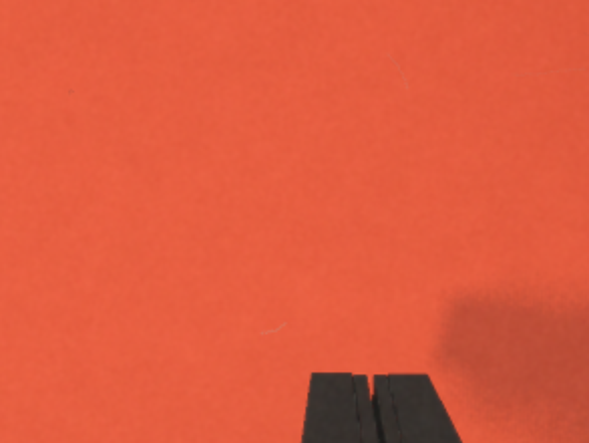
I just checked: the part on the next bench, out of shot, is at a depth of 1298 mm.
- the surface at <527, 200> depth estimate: 151 mm.
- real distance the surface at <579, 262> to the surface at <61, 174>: 109 mm.
